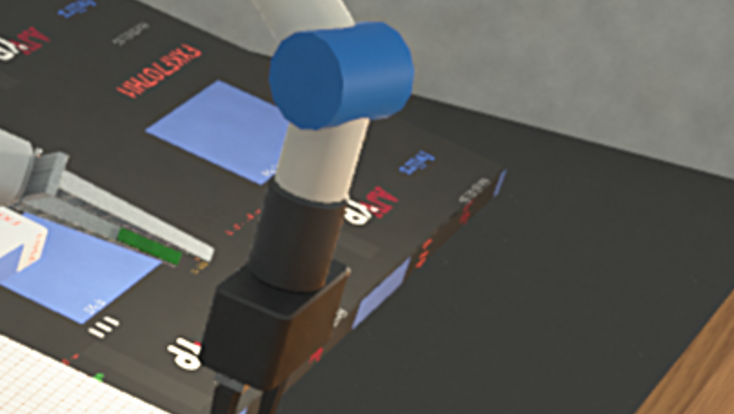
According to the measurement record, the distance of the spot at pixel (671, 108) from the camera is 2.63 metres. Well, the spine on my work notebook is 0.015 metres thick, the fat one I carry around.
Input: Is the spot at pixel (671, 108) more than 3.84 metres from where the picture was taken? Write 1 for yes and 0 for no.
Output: 0
